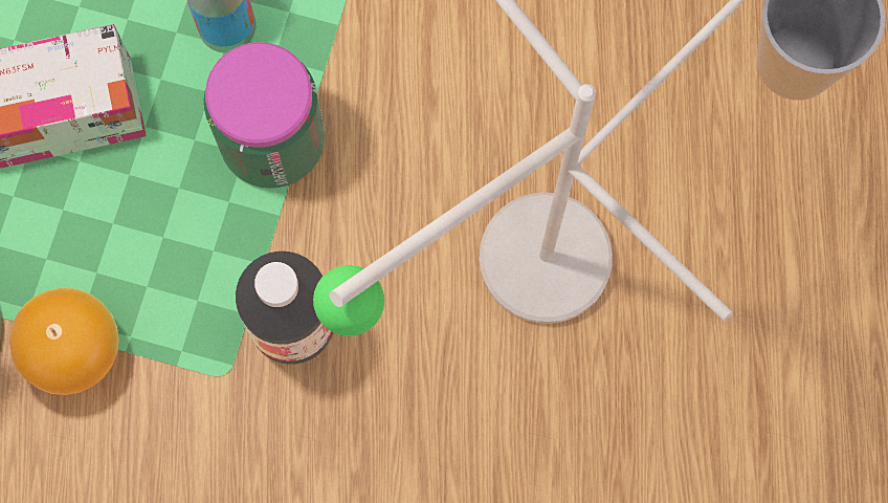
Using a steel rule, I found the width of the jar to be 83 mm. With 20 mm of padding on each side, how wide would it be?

123 mm

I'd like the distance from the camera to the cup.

1243 mm

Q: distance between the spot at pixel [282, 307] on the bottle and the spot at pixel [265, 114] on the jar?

147 mm

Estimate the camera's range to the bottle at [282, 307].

1268 mm

